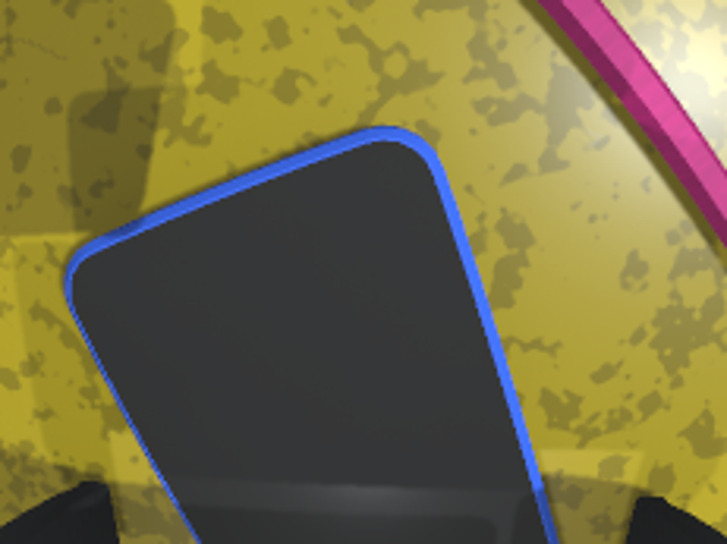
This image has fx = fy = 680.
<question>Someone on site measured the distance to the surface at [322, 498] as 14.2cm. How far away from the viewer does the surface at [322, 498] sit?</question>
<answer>14.2cm</answer>
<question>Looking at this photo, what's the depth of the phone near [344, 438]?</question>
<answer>13.8cm</answer>
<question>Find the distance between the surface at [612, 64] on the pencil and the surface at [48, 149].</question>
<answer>11.3cm</answer>
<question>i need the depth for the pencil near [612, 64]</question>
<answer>11.6cm</answer>
